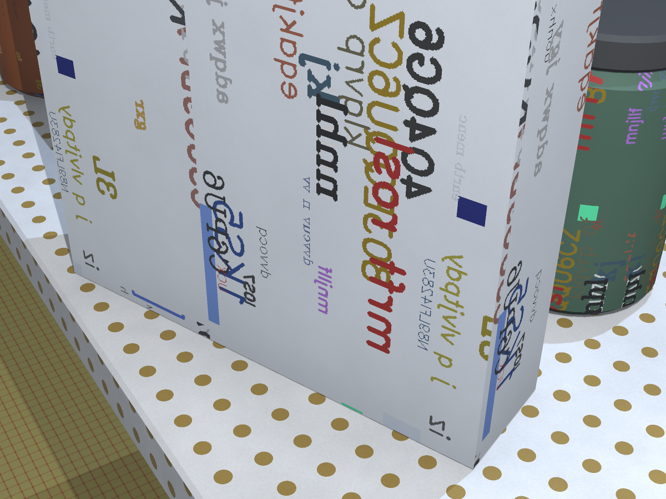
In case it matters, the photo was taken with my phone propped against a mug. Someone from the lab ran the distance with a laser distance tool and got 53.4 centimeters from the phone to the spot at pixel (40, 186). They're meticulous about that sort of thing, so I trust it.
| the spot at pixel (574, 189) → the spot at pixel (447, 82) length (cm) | 13.2 |
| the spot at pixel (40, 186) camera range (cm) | 53.4 |
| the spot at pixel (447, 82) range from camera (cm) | 29.3 |
